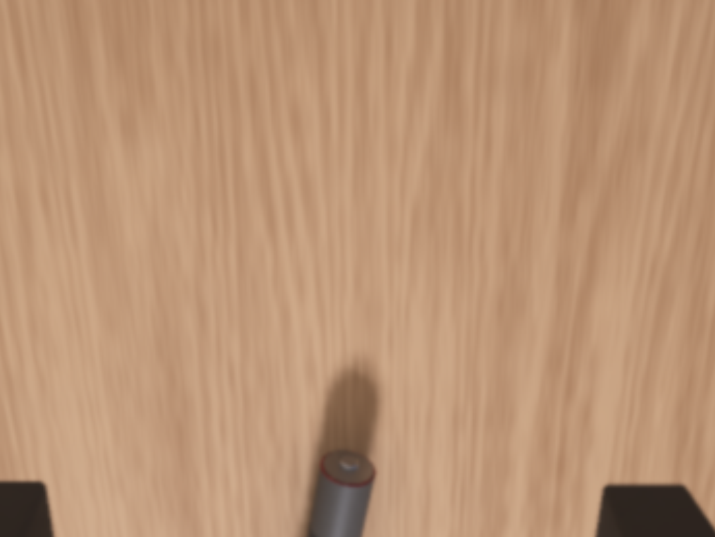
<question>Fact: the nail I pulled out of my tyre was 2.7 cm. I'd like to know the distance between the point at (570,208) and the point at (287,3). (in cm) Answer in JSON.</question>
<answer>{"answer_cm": 6}</answer>
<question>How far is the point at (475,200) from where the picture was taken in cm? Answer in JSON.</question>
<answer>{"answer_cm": 15.6}</answer>
